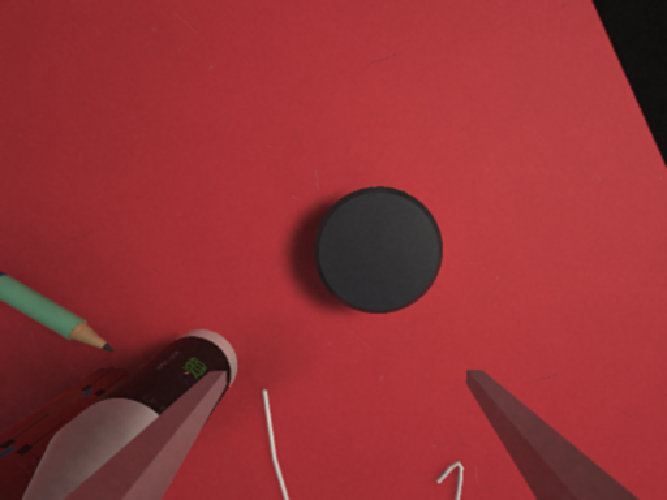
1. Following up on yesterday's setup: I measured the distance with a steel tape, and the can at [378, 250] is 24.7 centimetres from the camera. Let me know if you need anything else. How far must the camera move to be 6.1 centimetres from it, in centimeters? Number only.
18.6
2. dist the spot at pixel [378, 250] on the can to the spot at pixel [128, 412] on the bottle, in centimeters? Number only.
16.3
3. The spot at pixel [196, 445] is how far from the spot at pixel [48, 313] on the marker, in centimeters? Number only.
15.4
